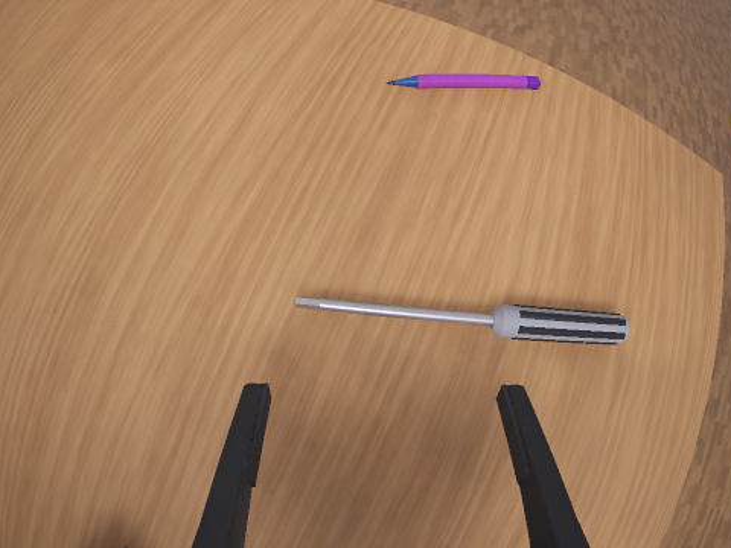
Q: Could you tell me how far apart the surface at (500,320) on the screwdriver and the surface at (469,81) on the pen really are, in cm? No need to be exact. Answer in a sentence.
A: In the real scene, the surface at (500,320) on the screwdriver and the surface at (469,81) on the pen are separated by 13 centimetres, point to point.
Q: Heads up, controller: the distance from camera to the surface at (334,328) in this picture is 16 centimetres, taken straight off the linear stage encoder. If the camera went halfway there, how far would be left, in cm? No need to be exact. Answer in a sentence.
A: That would be 8 centimetres.
